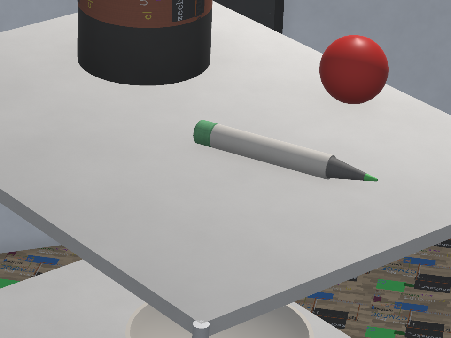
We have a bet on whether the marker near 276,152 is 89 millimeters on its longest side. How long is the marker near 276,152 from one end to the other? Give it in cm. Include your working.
Depth ≈ 107.0 cm
Opposite edges: (194, 130), (377, 180)
Size in pixels = sqrt((377 - 194)^2 + (180 - 130)^2) = 190 px
Focal length ≈ 1830 px
Real size = depth * size in pixels / focal length = 107.0 * 190 / 1830 = 11.1 cm
